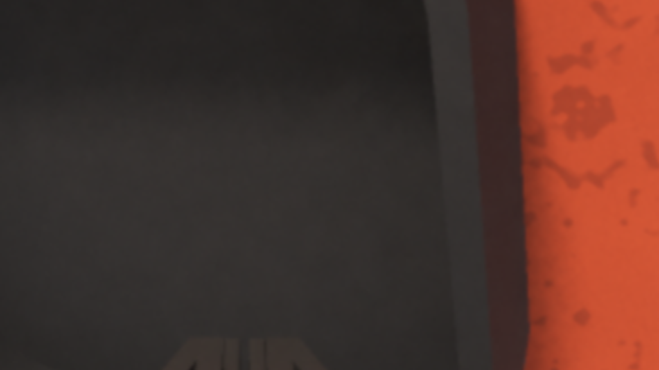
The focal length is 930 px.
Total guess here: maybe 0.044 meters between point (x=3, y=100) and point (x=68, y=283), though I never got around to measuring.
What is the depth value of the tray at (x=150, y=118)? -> 0.145 meters.
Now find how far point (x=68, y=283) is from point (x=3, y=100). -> 0.036 meters.
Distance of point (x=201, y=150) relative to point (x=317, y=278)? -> 0.028 meters.
